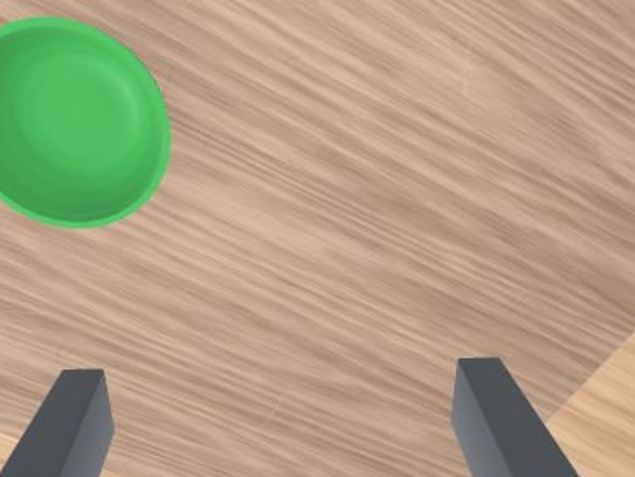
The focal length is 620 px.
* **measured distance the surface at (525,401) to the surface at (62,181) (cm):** 21
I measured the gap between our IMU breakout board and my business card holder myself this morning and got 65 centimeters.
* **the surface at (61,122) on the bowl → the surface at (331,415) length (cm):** 20
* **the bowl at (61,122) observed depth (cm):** 25
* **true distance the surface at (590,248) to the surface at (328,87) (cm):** 15
